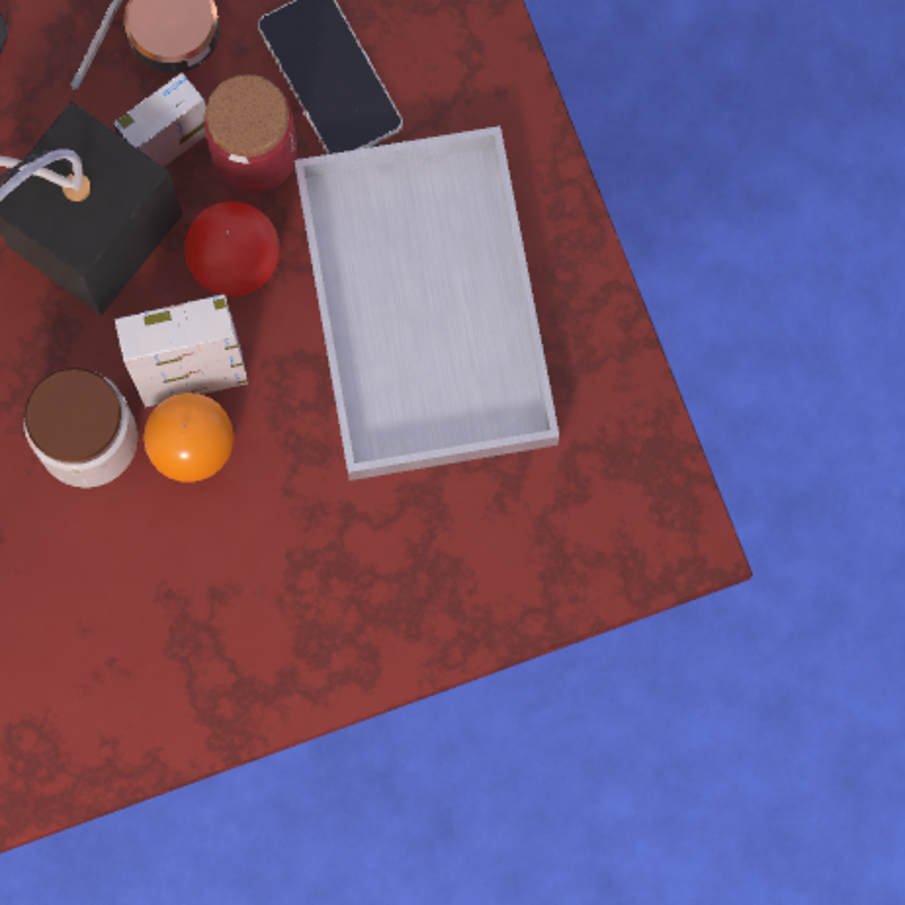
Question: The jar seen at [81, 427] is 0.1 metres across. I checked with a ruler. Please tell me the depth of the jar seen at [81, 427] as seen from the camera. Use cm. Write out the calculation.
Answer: True size = 10.0 cm (as stated)
Edges: (33, 451), (126, 404)
Size in pixels = √((126 − 33)² + (451 − 404)²) = 104 px
Focal length ≈ 2440 px
Depth = focal length × true size ÷ size in pixels = 2440 × 10.0 ÷ 104 = 234.6 cm
